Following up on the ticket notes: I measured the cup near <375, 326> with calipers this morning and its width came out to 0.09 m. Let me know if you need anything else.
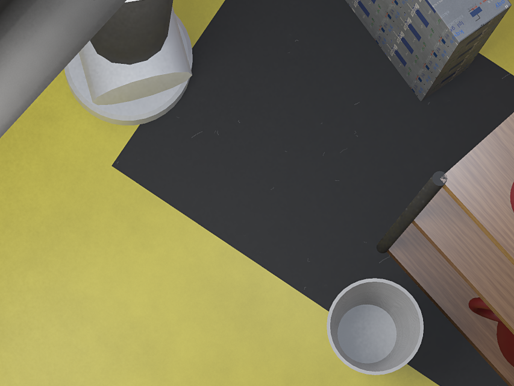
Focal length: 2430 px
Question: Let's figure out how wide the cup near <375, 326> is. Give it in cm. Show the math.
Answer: True size ≈ 9.0 cm (as stated)
No estimate is needed, so the answer is 9.0 cm.
